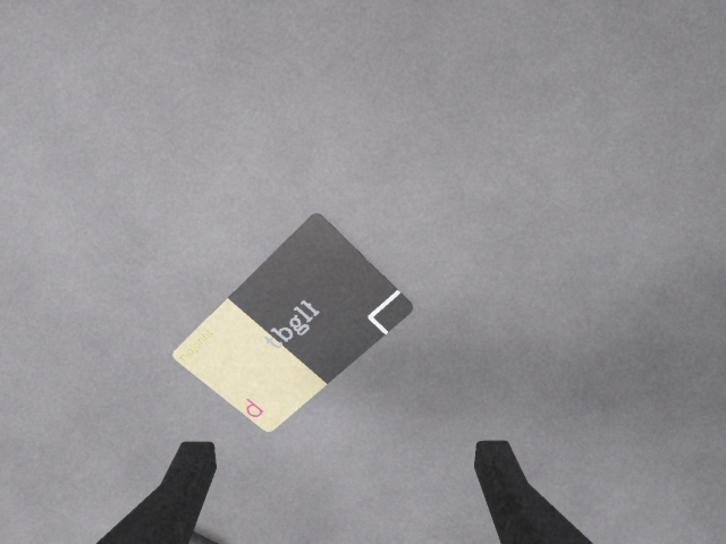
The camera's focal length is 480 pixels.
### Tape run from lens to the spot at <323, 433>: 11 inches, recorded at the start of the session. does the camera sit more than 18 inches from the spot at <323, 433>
no

